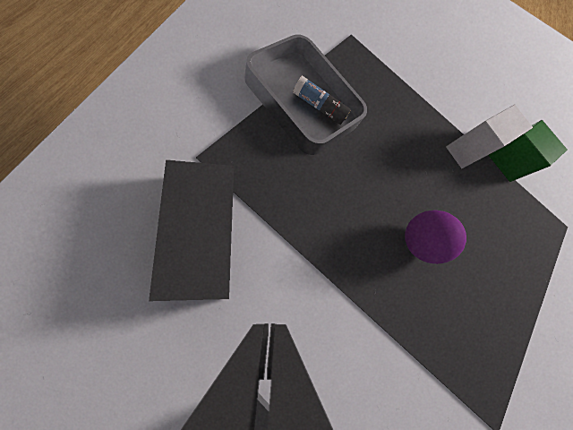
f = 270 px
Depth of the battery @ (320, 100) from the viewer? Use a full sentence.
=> The distance from the camera to the battery @ (320, 100) is 30.9 cm.
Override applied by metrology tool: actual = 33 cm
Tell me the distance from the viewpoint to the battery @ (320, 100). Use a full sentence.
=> The camera sees the battery @ (320, 100) at a depth of 33 cm.
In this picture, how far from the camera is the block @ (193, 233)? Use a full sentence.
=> Measured from the camera, the block @ (193, 233) is 23.3 cm away.
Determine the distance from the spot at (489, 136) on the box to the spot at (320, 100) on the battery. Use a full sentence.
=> The segment joining the spot at (489, 136) on the box and the spot at (320, 100) on the battery has a length of 21.8 cm.
